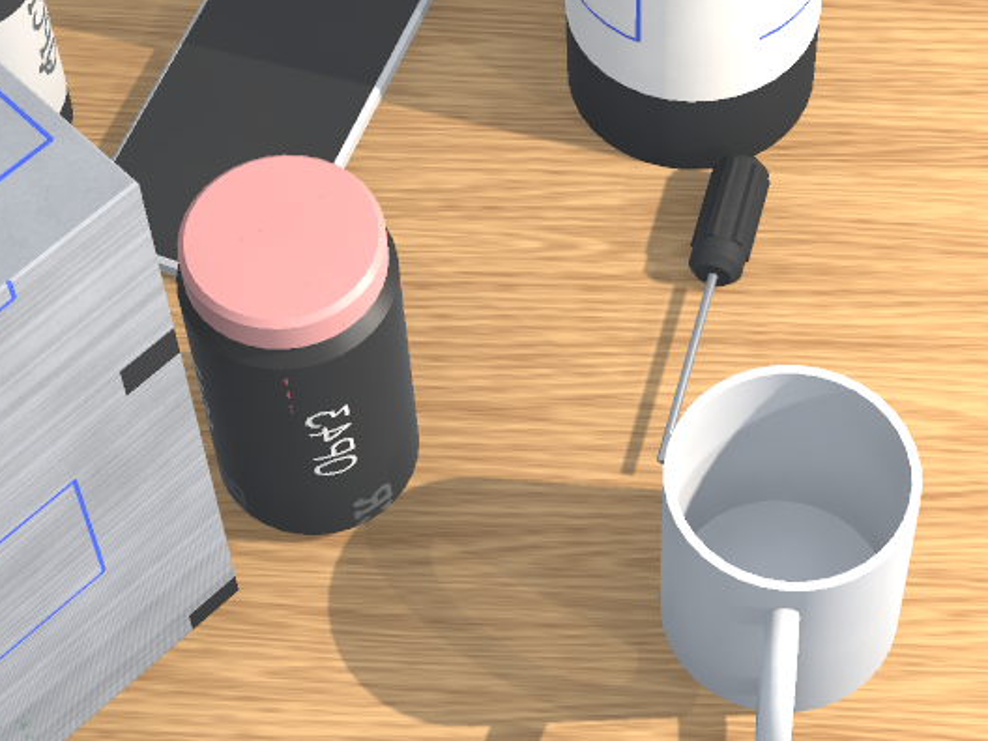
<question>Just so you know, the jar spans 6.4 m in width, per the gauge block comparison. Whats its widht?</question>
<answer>I think there's been a mix-up: it looks like 6.4 cm, not 6.4 m.</answer>
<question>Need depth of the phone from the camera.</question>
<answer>102.2 cm.</answer>
